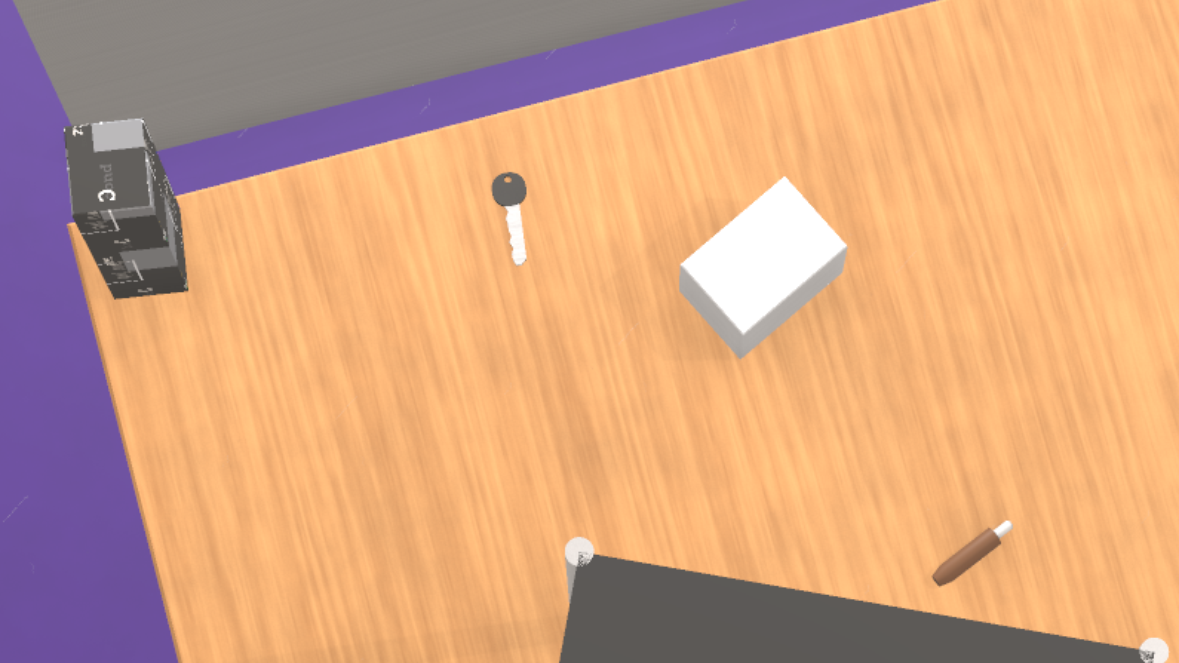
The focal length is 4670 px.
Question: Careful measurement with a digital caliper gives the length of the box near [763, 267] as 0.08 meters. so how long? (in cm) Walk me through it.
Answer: Physical size = 8.0 cm (given)
Answer: 8.0 cm
